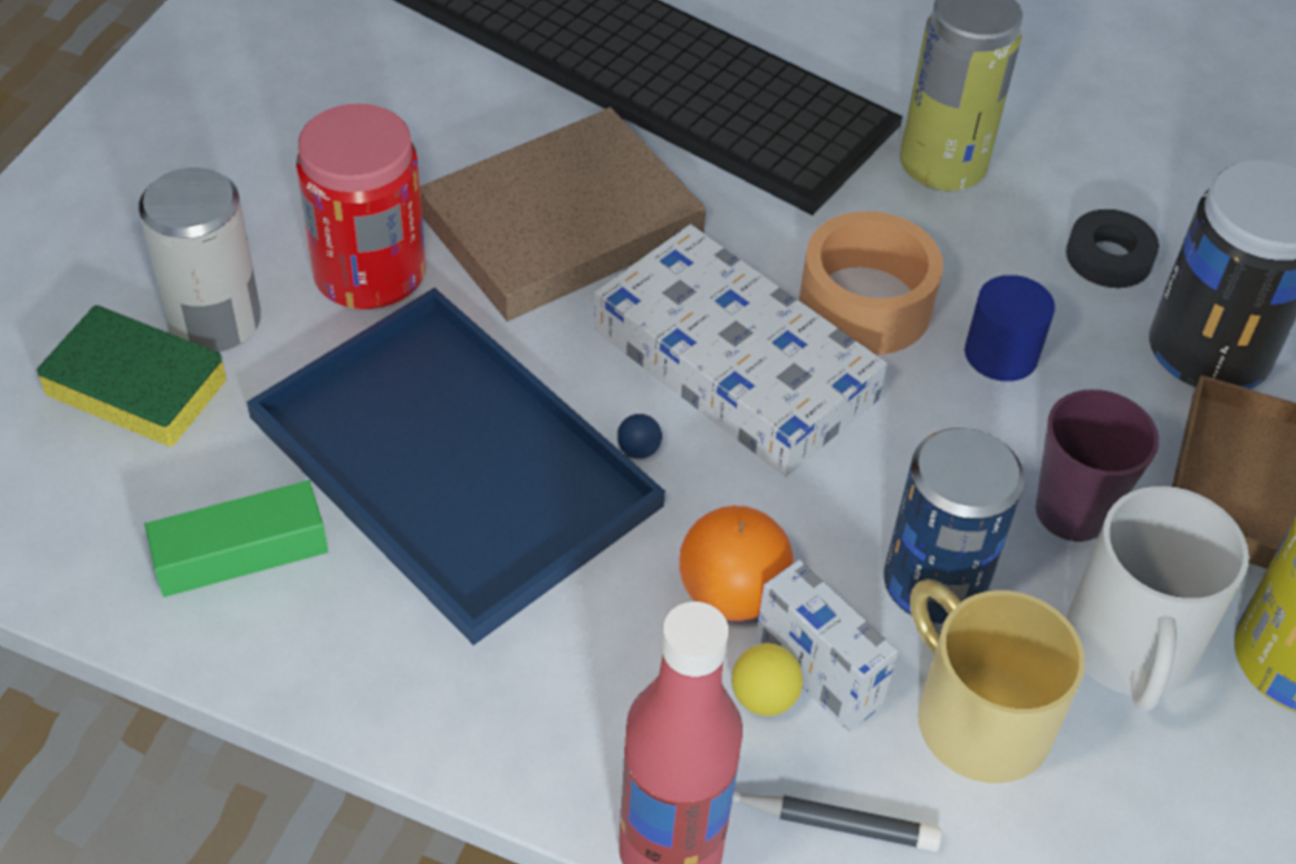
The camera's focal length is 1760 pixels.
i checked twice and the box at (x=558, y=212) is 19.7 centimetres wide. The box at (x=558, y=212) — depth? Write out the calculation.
True size ≈ 19.7 cm (your figure)
Edge pixels: (456, 257), (663, 163)
Apparent size = √((663 - 456)² + (257 - 163)²) = 227 px
Depth = focal length · true size / apparent size = 1760 · 19.7 / 227 = 152.7 cm
